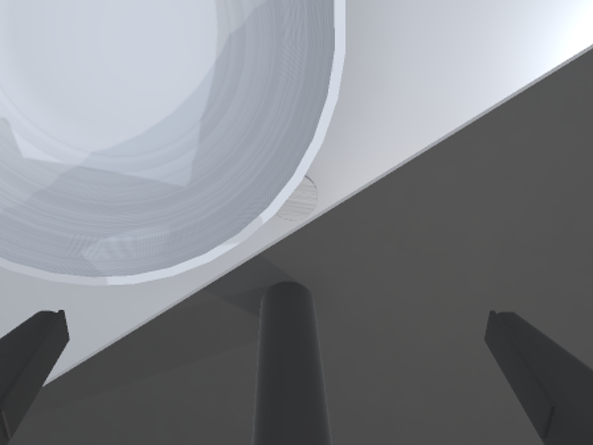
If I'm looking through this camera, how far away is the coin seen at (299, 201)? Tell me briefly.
Somewhere near 201 mm.

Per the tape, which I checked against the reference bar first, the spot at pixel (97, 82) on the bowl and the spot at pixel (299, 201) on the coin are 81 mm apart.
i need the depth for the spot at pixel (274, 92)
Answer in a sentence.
The camera is 174 mm from the spot at pixel (274, 92).

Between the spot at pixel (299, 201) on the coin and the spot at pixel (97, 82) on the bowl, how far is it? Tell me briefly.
81 mm

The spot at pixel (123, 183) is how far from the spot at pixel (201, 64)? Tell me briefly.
Straight line: 49 mm.

